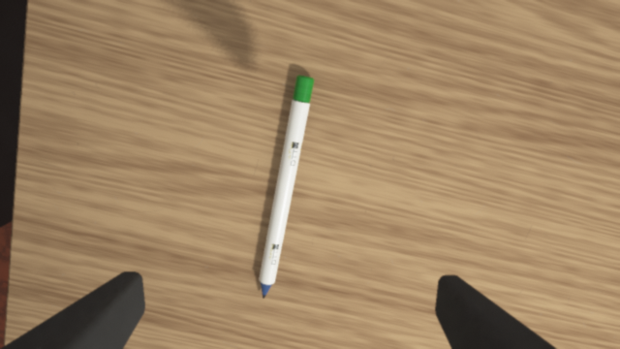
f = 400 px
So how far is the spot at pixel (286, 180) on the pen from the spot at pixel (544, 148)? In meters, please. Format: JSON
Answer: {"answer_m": 0.158}
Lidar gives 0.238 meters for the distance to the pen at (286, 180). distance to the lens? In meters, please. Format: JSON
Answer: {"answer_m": 0.238}
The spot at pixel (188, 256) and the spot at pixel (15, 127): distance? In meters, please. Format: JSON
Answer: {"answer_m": 0.713}
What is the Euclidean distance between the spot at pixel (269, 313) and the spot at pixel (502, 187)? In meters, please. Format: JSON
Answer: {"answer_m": 0.171}
